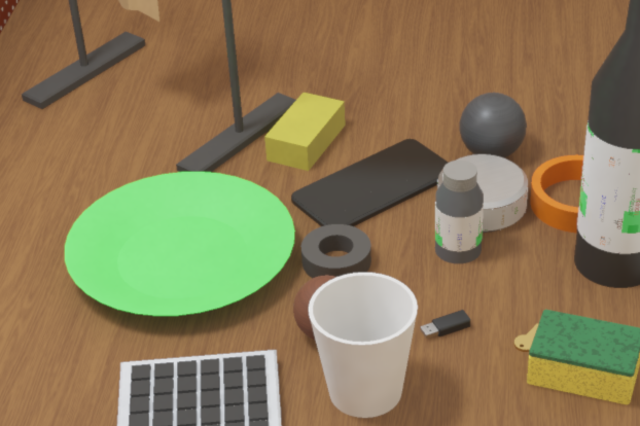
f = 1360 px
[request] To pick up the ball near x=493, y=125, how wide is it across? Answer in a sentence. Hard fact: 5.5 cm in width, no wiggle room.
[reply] The true width of the ball near x=493, y=125 is 5.5 cm.
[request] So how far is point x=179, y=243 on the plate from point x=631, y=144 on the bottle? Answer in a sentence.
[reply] The segment joining point x=179, y=243 on the plate and point x=631, y=144 on the bottle has a length of 36.1 cm.
